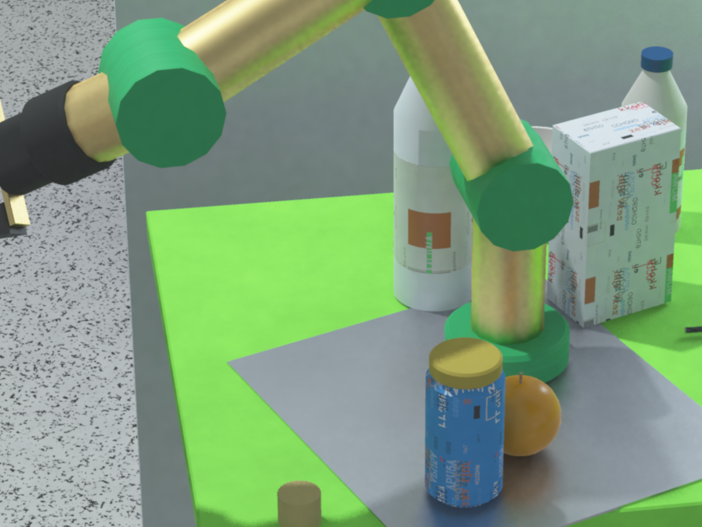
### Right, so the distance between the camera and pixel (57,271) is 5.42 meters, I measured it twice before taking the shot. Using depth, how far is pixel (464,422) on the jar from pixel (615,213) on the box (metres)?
0.43 meters

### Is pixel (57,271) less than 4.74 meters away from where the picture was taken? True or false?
false

